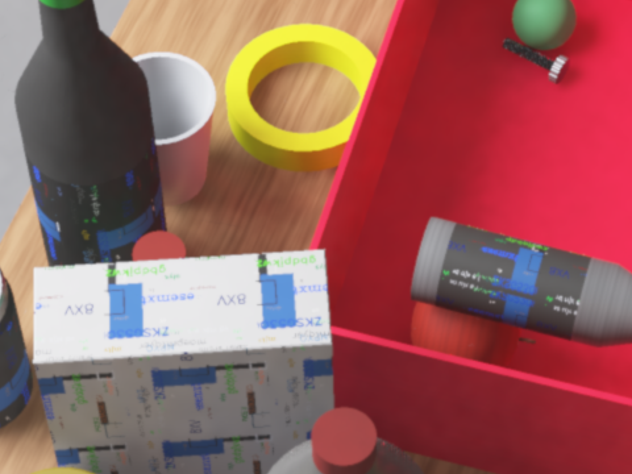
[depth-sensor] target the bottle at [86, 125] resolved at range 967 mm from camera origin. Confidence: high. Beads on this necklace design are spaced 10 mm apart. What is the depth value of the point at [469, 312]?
1005 mm

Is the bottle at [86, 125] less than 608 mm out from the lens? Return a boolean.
false

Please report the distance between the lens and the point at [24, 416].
1060 mm

